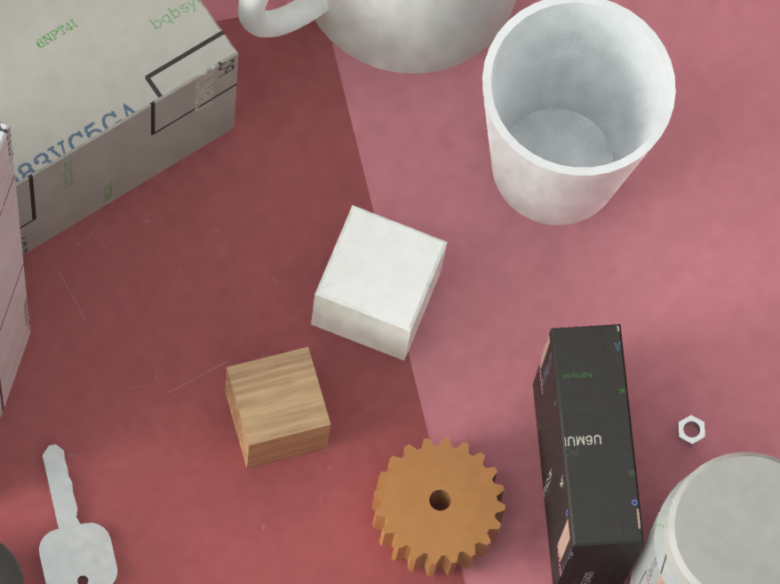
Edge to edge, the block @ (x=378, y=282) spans 0.04 metres.
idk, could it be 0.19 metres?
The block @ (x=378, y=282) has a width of 0.04 metres.
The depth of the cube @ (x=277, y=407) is 1.35 metres.
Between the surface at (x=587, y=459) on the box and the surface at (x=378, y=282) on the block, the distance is 0.11 metres.
